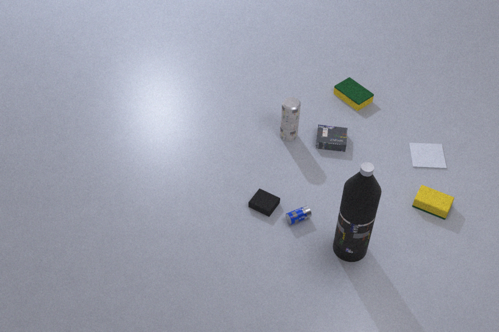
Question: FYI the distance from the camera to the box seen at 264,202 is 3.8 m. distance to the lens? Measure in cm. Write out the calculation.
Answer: Depth = 380.0 cm (from the question)
No estimate is needed, so the answer is 380.0 cm.
